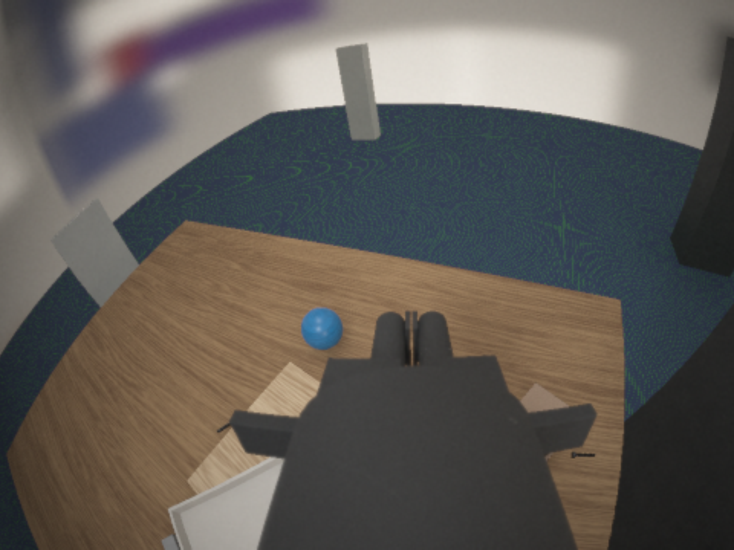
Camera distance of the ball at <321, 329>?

~40.2 centimeters

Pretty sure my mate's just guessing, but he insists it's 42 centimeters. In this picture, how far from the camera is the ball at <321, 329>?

~40.2 centimeters

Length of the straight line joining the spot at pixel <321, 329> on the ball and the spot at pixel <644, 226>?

~226.3 centimeters

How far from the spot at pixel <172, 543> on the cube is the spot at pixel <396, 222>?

~196.2 centimeters

